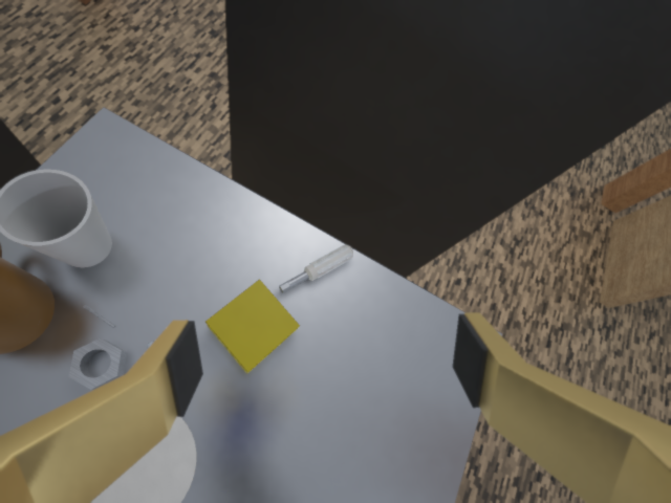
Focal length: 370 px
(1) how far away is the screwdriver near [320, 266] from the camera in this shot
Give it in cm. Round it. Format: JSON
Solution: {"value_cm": 42}
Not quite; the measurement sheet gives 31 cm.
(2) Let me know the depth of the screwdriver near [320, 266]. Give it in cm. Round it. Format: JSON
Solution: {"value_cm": 31}
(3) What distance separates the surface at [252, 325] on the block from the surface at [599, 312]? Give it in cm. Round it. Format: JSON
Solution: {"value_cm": 124}
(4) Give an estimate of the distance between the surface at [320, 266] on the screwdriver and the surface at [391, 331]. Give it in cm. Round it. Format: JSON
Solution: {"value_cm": 8}
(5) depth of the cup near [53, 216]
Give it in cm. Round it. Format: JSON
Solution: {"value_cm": 26}
